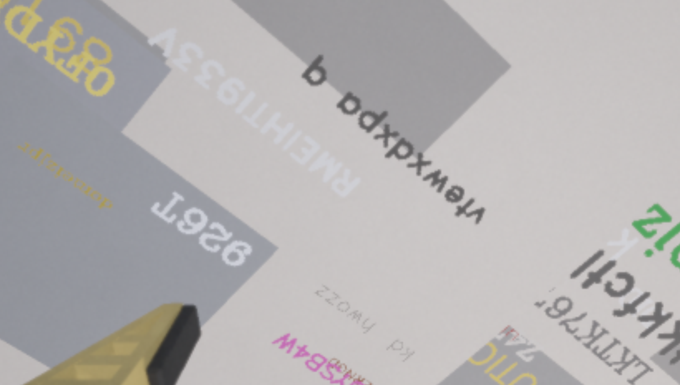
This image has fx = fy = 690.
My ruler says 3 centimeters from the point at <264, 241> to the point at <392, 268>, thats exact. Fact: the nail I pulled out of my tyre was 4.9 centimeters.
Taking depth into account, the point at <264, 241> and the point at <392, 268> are 3 centimeters apart.
